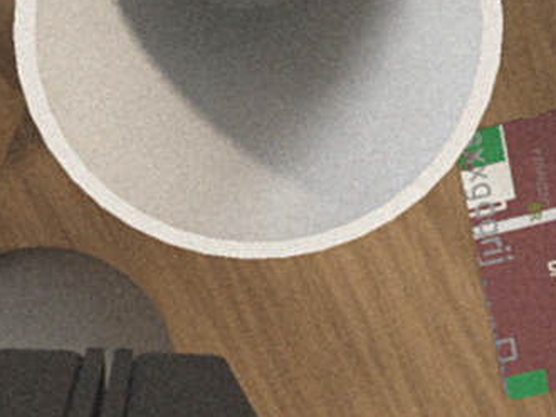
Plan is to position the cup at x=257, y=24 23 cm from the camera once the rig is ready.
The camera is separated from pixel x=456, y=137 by 18.4 cm.
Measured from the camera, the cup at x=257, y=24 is 25.9 cm away.
